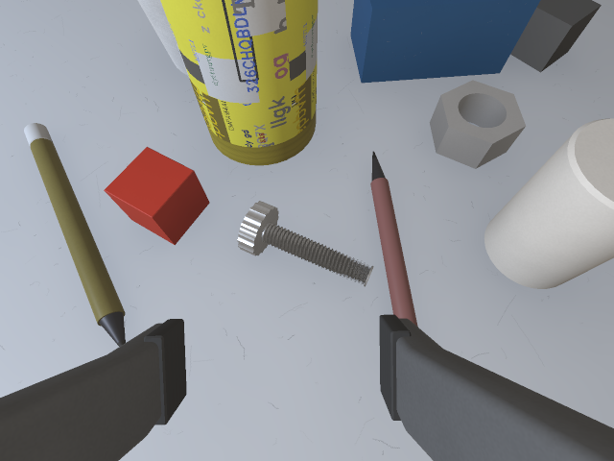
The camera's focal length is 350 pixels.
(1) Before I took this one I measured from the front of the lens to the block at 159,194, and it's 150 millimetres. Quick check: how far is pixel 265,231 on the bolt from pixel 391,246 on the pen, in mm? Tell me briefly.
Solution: I get 57 millimetres.
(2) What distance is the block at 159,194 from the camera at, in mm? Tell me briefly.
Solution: It's 150 millimetres away.
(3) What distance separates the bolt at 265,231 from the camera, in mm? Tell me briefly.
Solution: 155 millimetres.
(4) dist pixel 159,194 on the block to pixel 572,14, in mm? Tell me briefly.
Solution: I get 244 millimetres.
